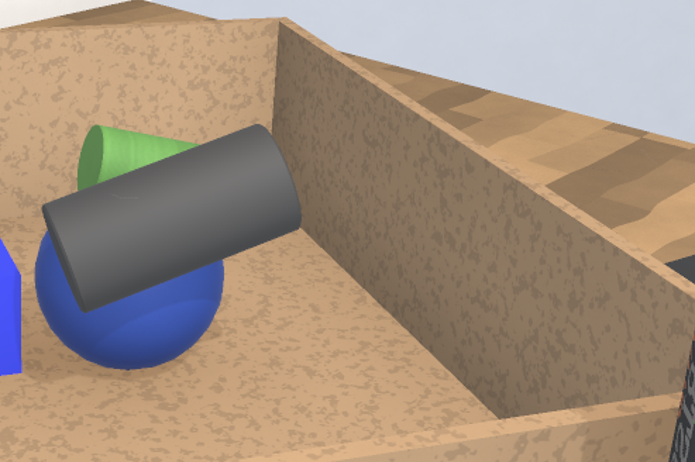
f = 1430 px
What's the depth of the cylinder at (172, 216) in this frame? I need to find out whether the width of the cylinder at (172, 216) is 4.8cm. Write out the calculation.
Actual size ≈ 3.0 cm
Endpoints: (154, 164), (195, 270)
Size in the image = √((195 - 154)² + (270 - 164)²) = 114 px
Depth = focal length · actual size / size in the image = 1430 · 3.0 / 114 = 37.6 cm
